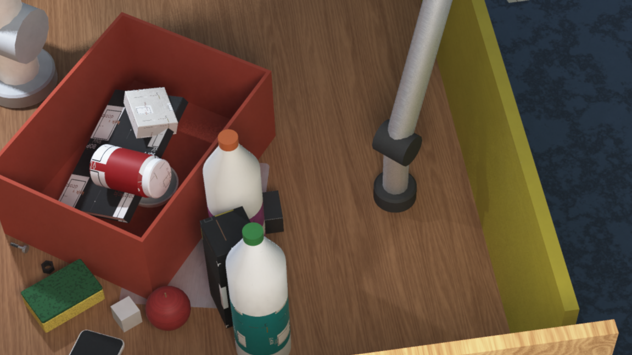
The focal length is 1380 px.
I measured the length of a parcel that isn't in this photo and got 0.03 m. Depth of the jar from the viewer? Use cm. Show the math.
Actual span ≈ 13.3 cm
Edge pixels: (91, 161), (169, 181)
Span in pixels = sqrt((169 - 91)^2 + (181 - 161)^2) = 81 px
Depth = focal length * actual span / span in pixels = 1380 * 13.3 / 81 = 226.6 cm
